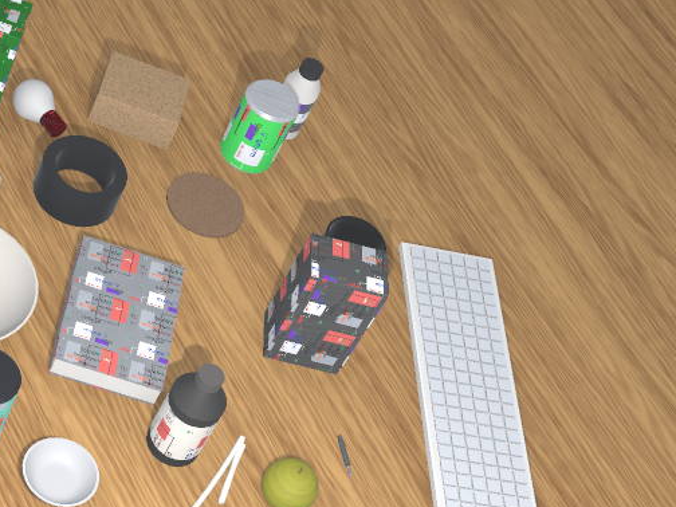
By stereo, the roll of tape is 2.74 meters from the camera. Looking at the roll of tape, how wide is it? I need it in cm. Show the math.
Distance from the camera ≈ 274.0 cm (given)
Endpoints: (40, 164), (119, 198)
Size in pixels = √((119 - 40)² + (198 - 164)²) = 86 px
Focal length ≈ 1730 px
Actual size = distance from the camera · size in pixels / focal length = 274.0 · 86 / 1730 = 13.6 cm
